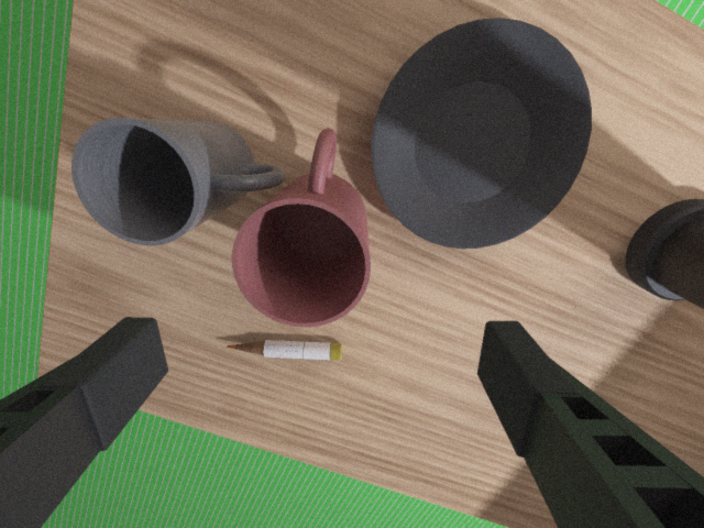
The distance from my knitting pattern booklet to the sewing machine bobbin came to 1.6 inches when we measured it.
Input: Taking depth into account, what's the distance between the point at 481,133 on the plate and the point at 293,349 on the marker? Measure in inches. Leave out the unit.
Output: 10.2
